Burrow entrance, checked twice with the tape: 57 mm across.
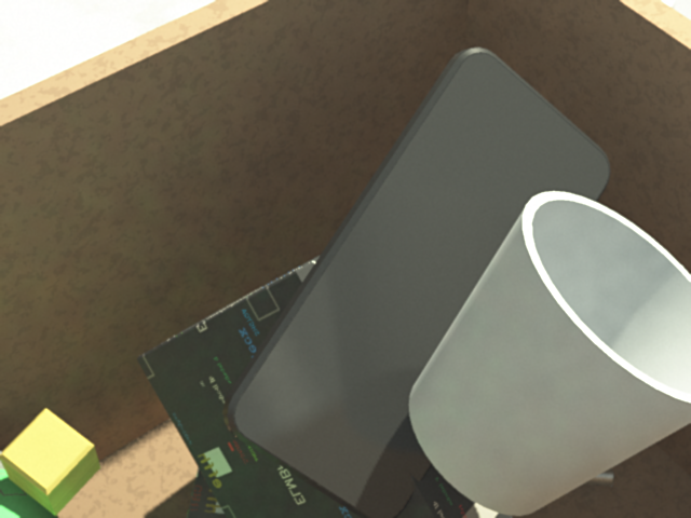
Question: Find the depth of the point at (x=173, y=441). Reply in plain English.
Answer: 561 mm, roughly.

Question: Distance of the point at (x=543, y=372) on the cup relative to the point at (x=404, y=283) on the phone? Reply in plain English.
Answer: About 81 mm apart.

